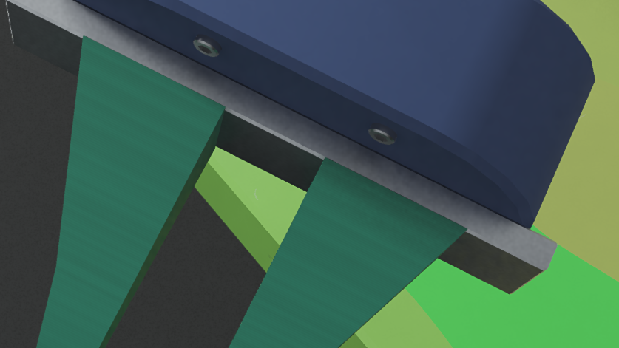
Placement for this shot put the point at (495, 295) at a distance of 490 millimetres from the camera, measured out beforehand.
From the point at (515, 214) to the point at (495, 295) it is 209 millimetres.
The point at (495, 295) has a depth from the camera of 490 millimetres.
